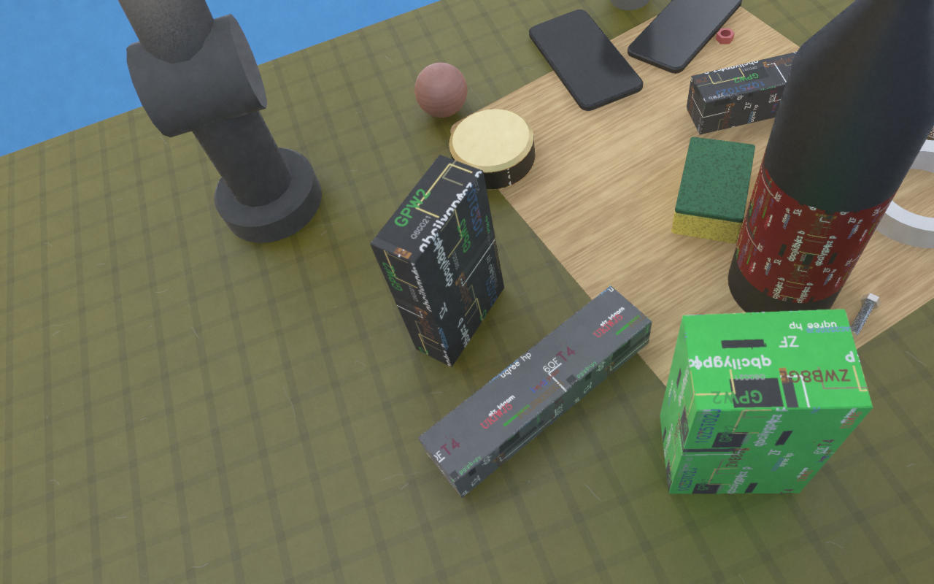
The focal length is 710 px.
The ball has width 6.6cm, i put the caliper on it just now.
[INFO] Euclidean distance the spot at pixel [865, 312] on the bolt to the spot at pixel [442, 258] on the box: 42.7cm
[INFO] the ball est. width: 6.6cm
